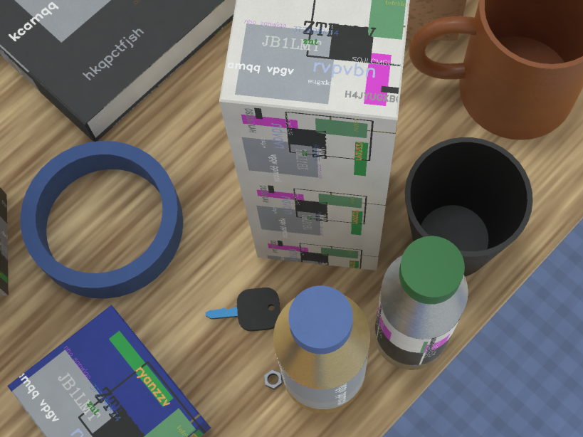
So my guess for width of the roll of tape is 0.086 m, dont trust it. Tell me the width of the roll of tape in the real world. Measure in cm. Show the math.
Distance from the camera ≈ 60.2 cm
Edge pixels: (47, 163), (159, 275)
Apparent size = √((159 - 47)² + (275 - 163)²) = 158 px
Focal length ≈ 990 px
Actual size = distance from the camera · apparent size / focal length = 60.2 · 158 / 990 = 9.6 cm
